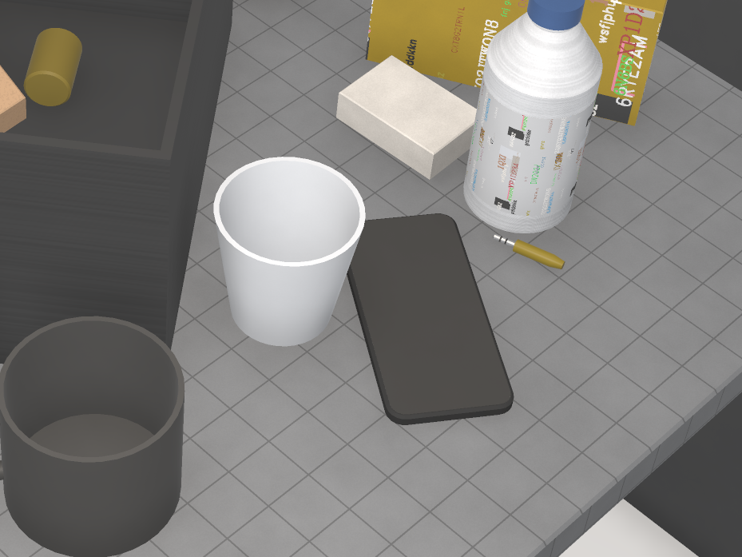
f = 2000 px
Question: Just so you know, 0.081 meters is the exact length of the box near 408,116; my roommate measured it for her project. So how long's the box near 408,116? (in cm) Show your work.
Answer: Physical size ≈ 8.1 cm (from the question)
So the length is 8.1 cm.
